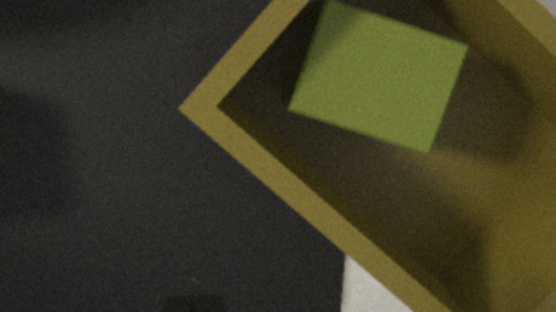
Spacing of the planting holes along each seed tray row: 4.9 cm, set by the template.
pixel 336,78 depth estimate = 18.4 cm
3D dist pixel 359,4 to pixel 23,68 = 13 cm
